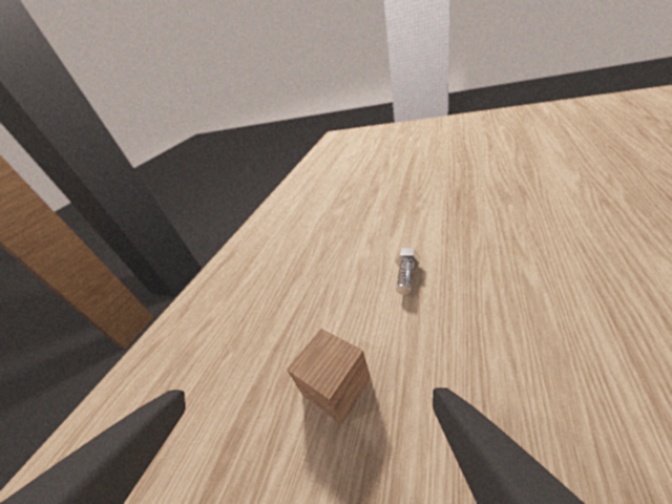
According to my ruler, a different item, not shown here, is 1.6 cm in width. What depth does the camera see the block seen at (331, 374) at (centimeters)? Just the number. 16.5
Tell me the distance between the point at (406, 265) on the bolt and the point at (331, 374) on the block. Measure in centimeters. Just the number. 12.1
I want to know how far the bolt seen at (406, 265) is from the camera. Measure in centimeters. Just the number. 24.9
